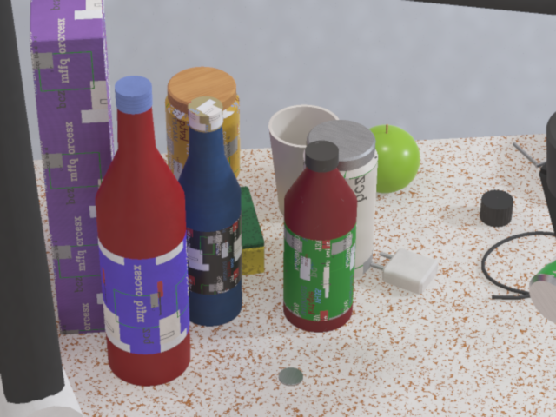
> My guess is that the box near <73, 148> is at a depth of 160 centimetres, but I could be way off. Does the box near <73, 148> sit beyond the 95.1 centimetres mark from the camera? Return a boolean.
true
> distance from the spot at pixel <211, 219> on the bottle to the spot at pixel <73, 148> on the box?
Around 14.5 centimetres, point to point.
